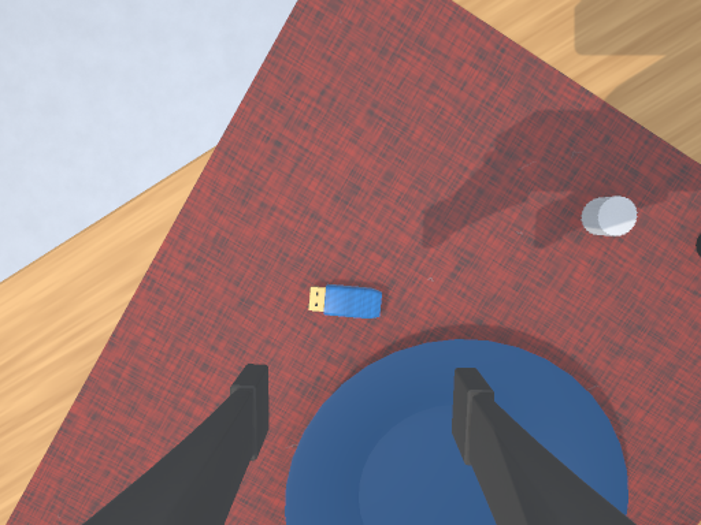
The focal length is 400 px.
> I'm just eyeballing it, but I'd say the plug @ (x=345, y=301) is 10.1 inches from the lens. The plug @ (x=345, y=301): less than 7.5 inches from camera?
no
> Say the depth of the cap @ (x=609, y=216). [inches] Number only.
8.6
